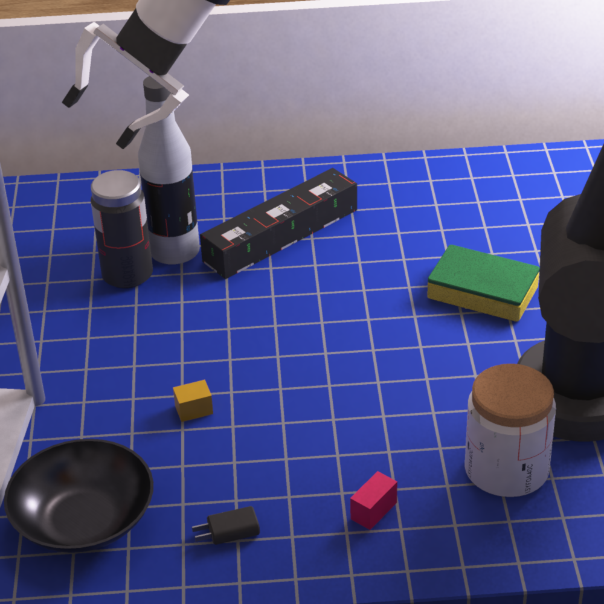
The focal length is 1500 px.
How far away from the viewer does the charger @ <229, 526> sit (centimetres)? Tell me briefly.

Roughly 143 cm.

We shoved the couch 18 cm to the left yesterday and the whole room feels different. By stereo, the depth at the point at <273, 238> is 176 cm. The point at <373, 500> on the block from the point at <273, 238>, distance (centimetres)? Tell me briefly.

44 cm

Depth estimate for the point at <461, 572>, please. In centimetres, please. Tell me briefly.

139 cm from the camera.

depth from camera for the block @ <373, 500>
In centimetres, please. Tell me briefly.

143 cm.

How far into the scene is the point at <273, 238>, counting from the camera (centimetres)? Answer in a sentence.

The stated value is 176 cm.

